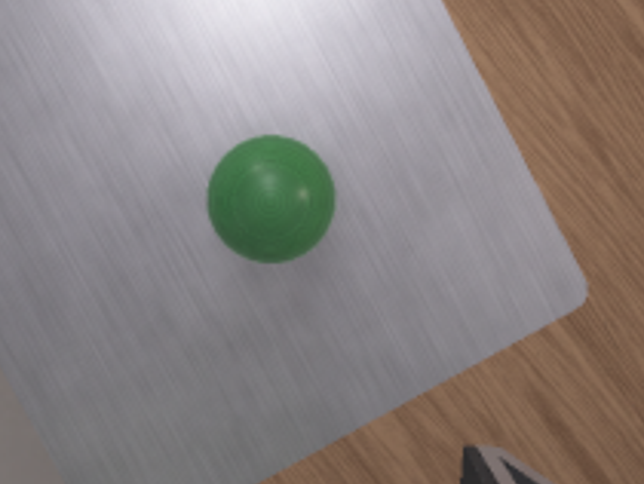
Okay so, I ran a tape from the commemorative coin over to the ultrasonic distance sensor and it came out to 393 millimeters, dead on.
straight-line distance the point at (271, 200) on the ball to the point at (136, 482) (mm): 207
